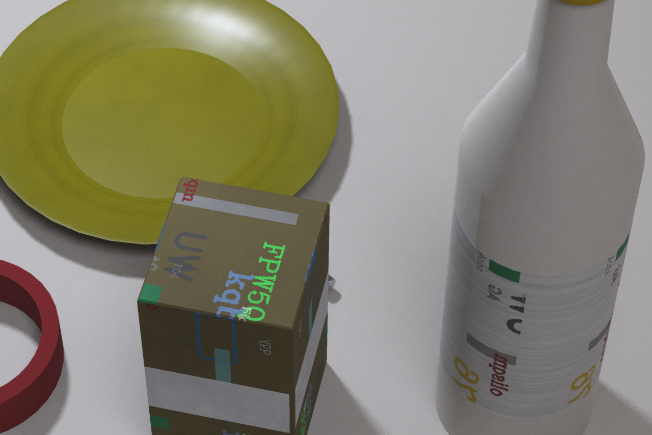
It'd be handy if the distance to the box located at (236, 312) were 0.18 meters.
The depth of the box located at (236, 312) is 0.817 meters.
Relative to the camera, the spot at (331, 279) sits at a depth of 0.971 meters.
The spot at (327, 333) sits 0.963 meters from the camera.
